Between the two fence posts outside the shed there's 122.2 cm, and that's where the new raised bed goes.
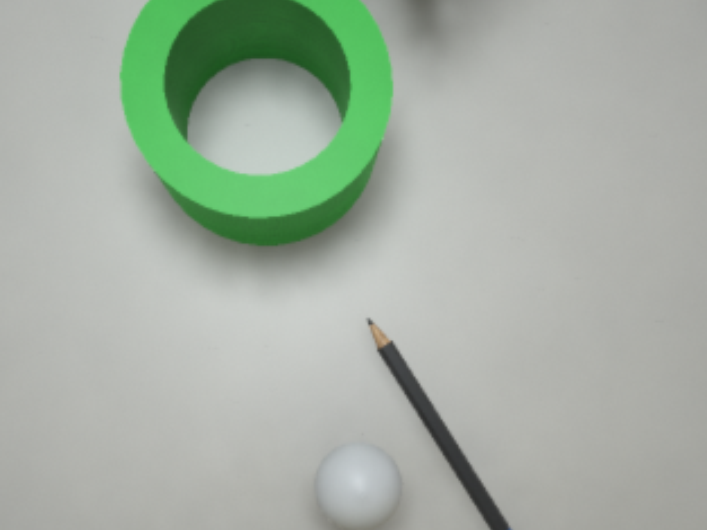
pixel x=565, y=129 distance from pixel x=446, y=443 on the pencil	16.9 cm
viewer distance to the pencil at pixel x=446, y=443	26.6 cm
